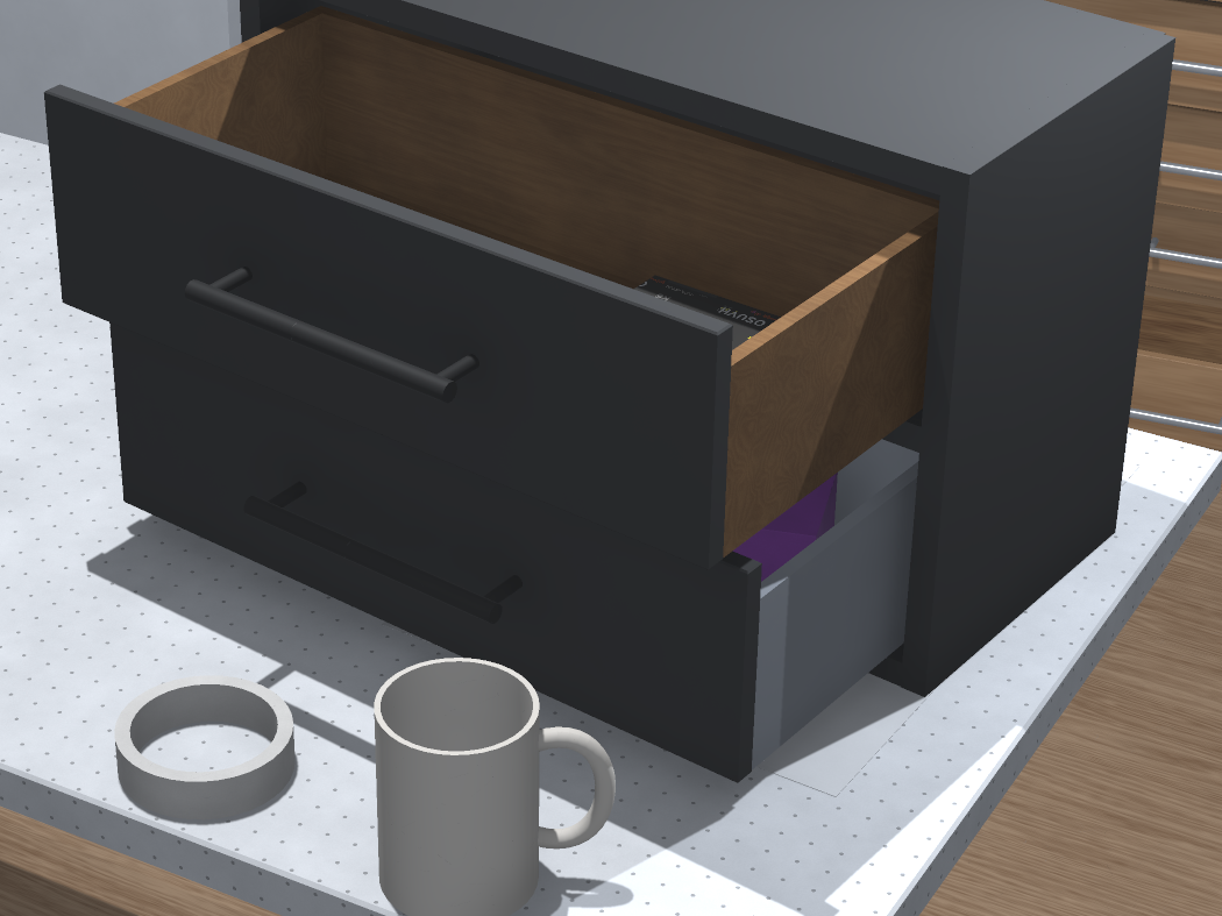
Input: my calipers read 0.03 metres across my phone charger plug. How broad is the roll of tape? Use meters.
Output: Looks like 0.09 metres.
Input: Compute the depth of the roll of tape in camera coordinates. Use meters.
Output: Approximately 1.52 metres.
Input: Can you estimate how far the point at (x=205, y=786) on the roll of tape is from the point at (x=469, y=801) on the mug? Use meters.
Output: It comes to 0.17 metres.
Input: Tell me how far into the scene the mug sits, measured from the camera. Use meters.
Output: 1.41 metres.
